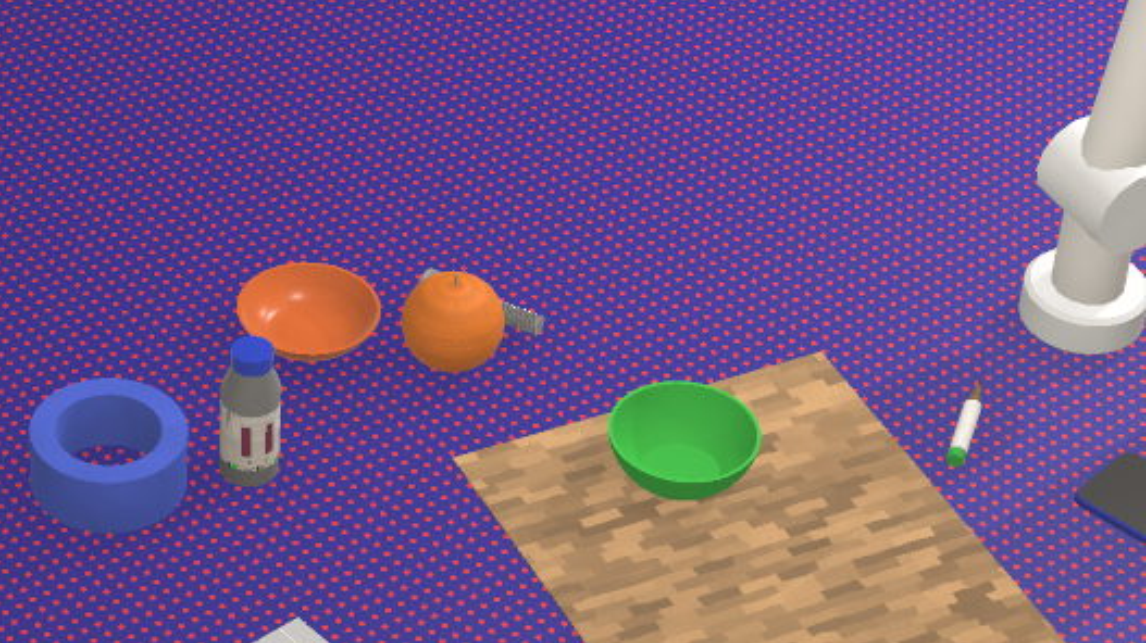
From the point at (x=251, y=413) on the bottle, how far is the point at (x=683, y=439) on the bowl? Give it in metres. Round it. Just about 0.3 metres.
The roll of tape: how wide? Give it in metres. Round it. Around 0.1 metres across.
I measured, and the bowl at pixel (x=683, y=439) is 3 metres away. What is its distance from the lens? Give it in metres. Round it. The stated value is 3 metres.
